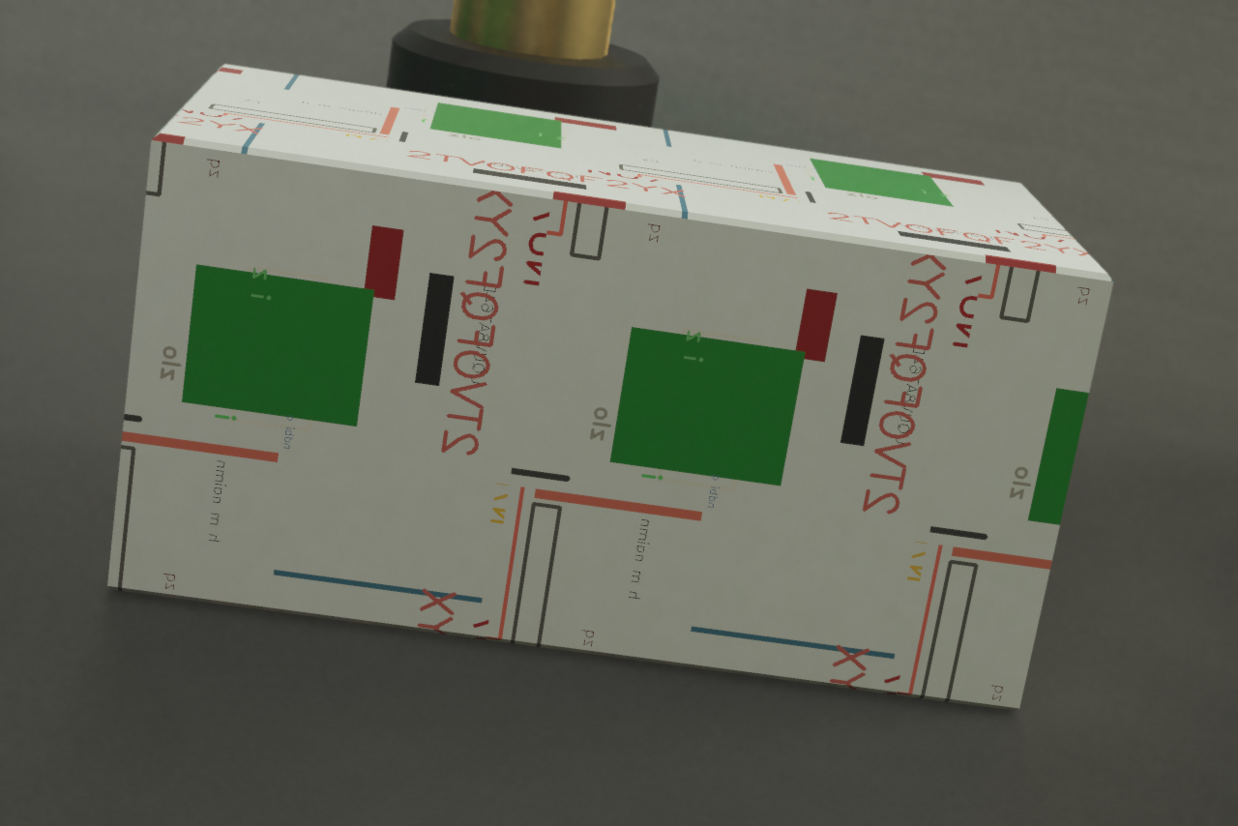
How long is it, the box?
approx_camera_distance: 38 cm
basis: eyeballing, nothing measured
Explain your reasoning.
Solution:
Depth ≈ 31.3 cm
Edge pixels: (133, 322), (1076, 449)
Size in pixels = √((1076 − 133)² + (449 − 322)²) = 952 px
Focal length ≈ 2340 px
Physical size = depth × size in pixels ÷ focal length = 31.3 × 952 ÷ 2340 = 12.7 cm
